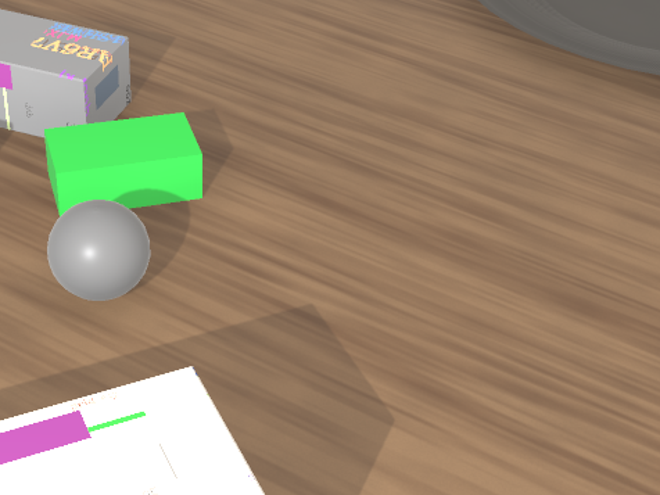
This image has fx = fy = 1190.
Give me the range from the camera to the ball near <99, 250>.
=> approximately 17.6 inches
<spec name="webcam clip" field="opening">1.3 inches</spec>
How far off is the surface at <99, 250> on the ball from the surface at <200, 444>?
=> approximately 5.7 inches
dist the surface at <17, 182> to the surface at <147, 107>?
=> approximately 3.4 inches
